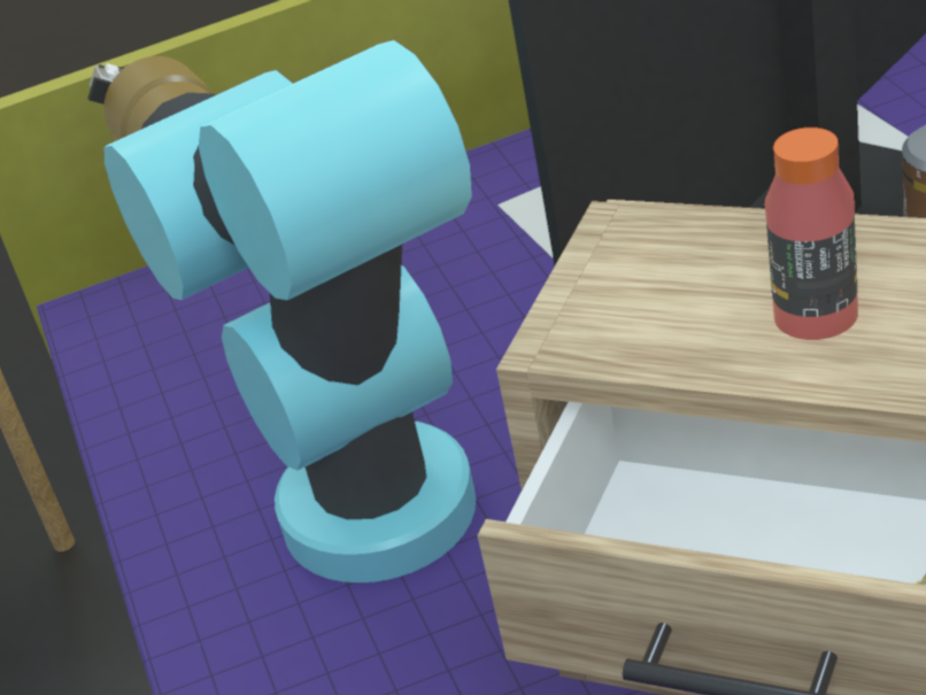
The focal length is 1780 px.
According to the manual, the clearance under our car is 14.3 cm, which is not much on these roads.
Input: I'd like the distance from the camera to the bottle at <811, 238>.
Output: 87.4 cm.
